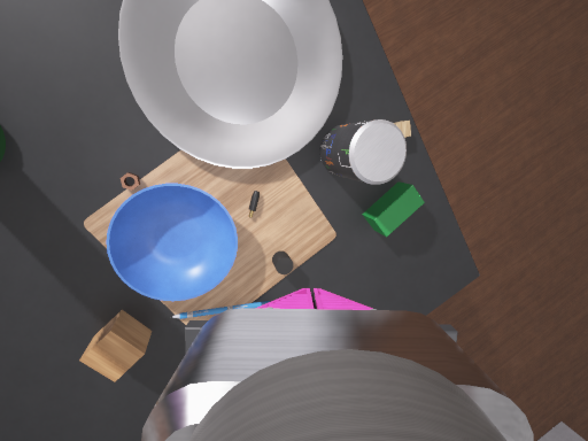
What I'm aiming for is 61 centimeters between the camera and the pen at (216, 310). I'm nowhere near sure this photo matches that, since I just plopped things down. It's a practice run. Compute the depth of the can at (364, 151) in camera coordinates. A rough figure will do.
35 centimeters.
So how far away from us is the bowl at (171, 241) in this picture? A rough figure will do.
43 centimeters.
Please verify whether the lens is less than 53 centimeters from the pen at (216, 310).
Yes.
